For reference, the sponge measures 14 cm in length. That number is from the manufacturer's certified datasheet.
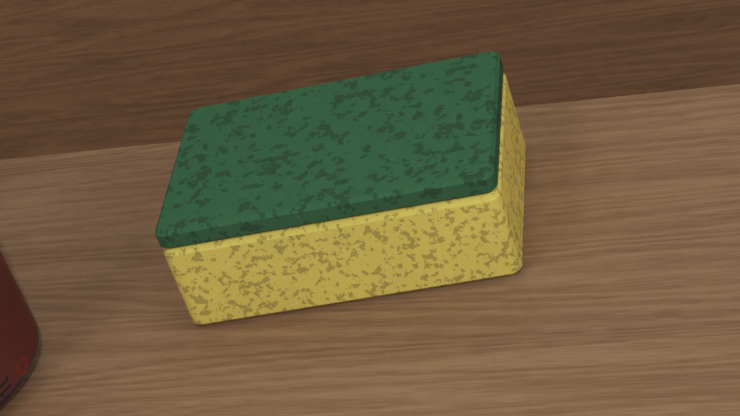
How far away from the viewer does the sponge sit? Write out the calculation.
Real size ≈ 14.0 cm (given)
Endpoints: (156, 227), (525, 158)
Apparent size = √((525 - 156)² + (227 - 158)²) = 375 px
Focal length ≈ 1860 px
Distance from the camera = focal length · real size / apparent size = 1860 · 14.0 / 375 = 69.4 cm
